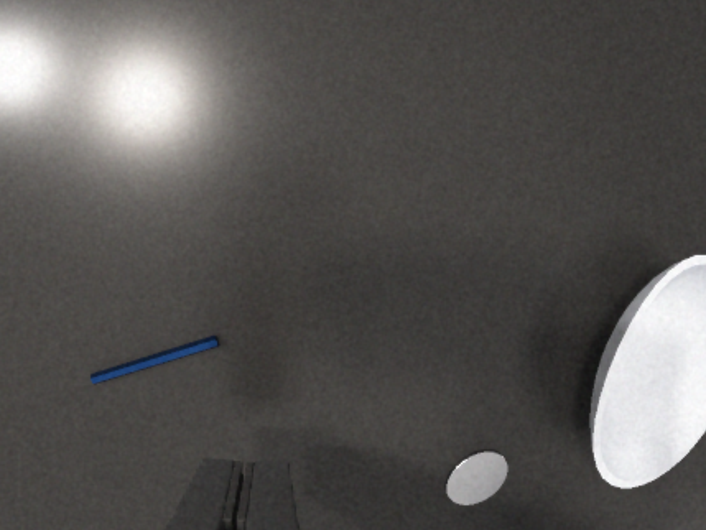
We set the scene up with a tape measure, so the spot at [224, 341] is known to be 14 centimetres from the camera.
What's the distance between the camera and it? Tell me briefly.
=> That's 14 centimetres.
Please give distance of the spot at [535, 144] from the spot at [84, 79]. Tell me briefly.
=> It comes to 16.3 centimetres.
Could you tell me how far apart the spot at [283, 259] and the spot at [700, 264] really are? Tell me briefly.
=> I get 17.1 centimetres.
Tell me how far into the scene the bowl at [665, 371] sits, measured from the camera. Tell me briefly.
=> 17.4 centimetres.
